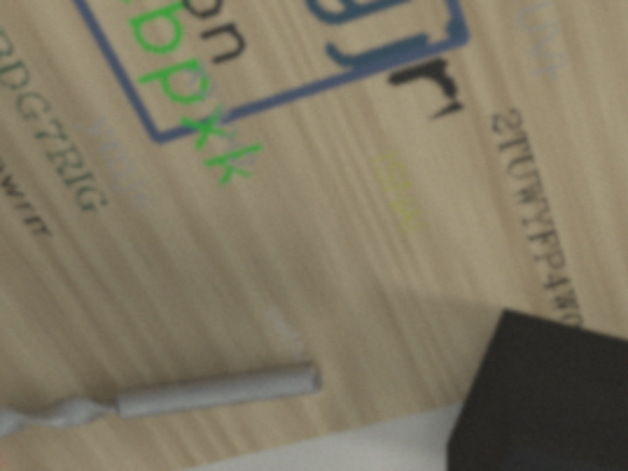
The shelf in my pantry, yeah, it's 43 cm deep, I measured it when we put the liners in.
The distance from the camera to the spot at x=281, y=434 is 15 cm.
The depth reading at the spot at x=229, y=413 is 15 cm.
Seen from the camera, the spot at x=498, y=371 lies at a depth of 13 cm.
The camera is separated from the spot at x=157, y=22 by 12 cm.
